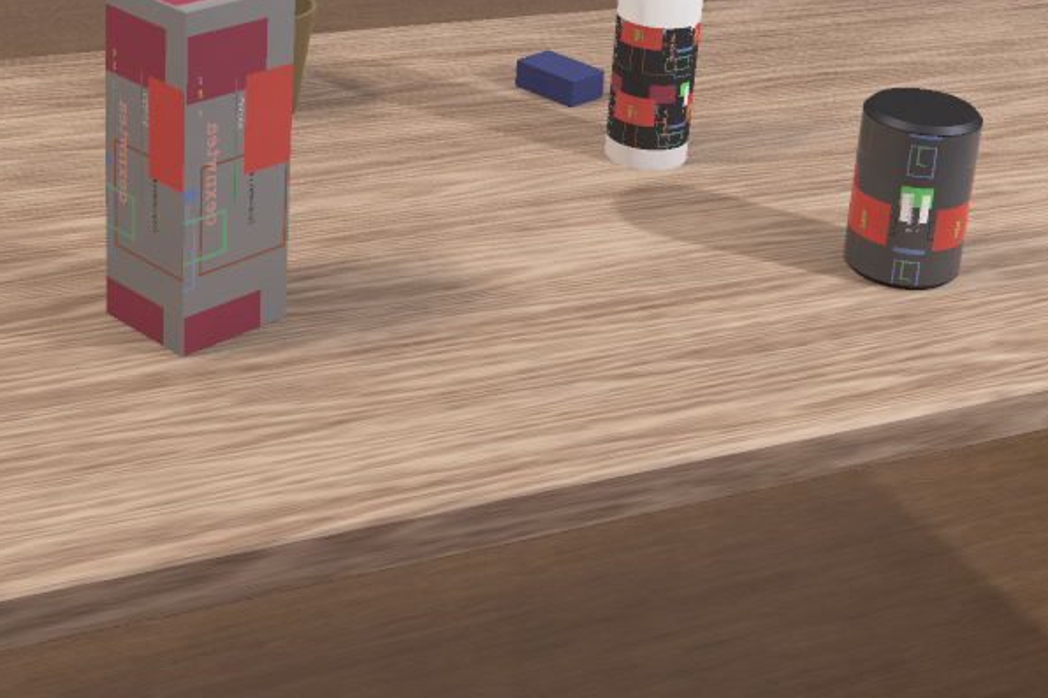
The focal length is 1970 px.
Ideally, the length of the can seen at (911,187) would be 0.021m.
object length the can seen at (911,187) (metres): 0.124
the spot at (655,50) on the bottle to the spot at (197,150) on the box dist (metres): 0.4
